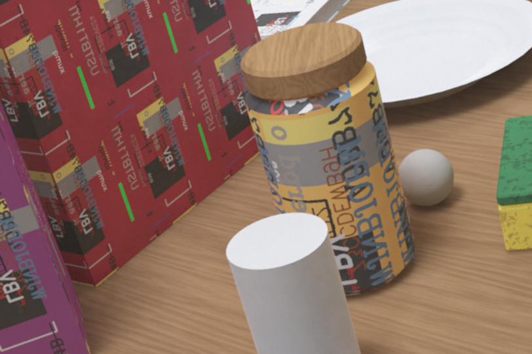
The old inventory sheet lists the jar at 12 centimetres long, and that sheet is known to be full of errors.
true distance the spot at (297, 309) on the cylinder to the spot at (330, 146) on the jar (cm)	9
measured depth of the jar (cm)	55
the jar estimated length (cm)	13
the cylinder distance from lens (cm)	48
